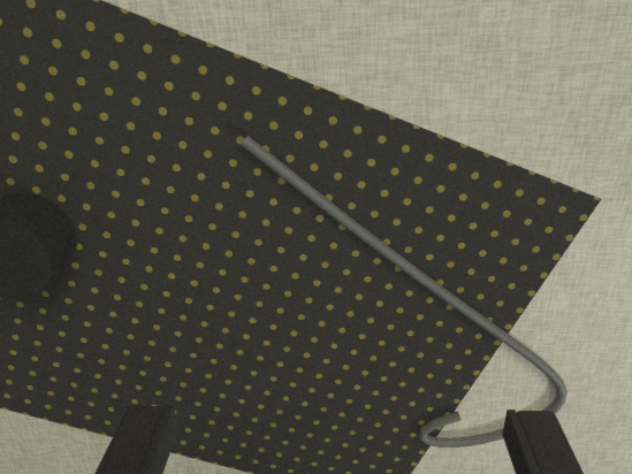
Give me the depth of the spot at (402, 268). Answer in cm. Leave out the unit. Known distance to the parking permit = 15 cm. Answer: 30.1
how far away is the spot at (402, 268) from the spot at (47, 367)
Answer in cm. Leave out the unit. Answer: 24.8
